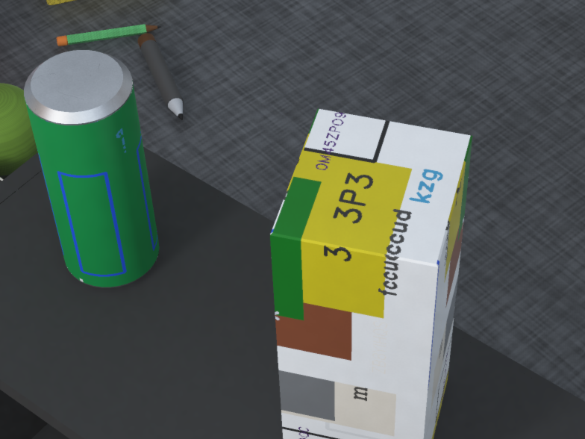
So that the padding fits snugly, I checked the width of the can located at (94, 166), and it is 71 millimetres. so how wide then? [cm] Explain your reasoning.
True size: about 7.1 cm, as given
No estimate is needed, so the answer is 7.1 cm.
